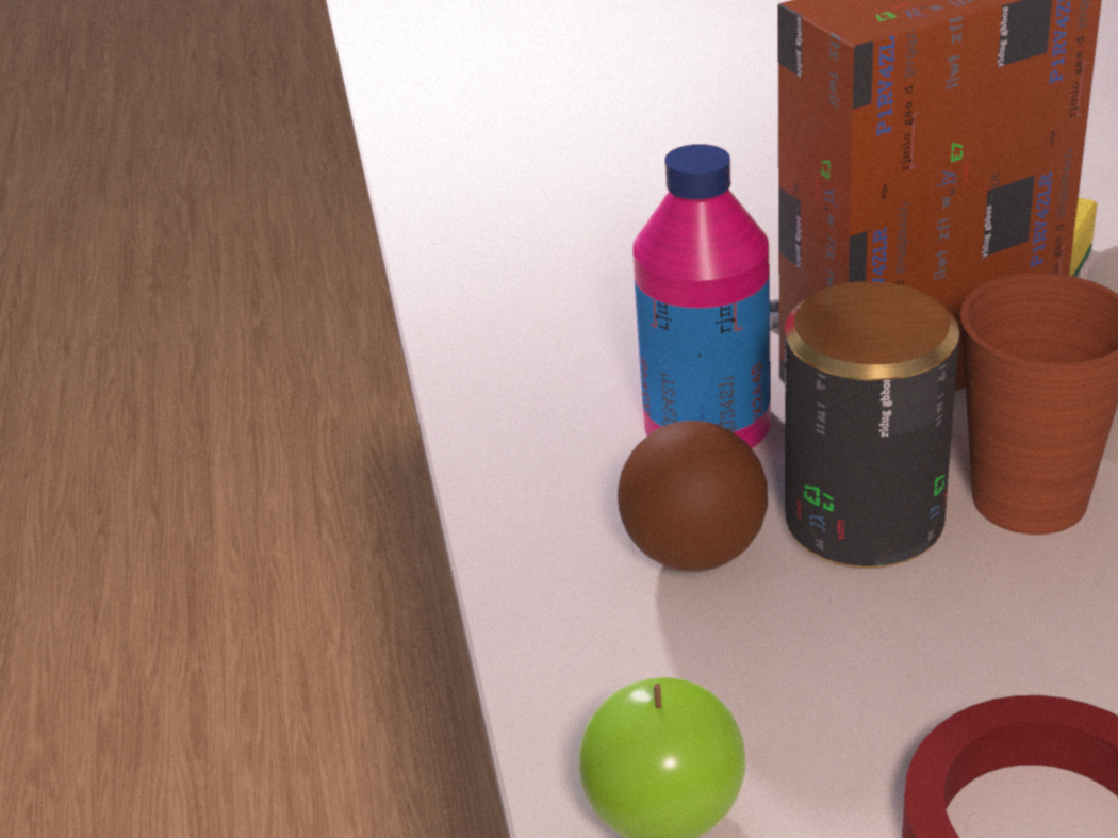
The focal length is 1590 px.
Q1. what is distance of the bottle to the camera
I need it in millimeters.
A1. 728

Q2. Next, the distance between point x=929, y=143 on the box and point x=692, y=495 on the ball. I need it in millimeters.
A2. 198

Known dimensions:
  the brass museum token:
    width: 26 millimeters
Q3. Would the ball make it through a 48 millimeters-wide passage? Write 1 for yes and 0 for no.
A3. 0

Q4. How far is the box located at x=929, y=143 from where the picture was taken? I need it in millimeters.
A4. 726

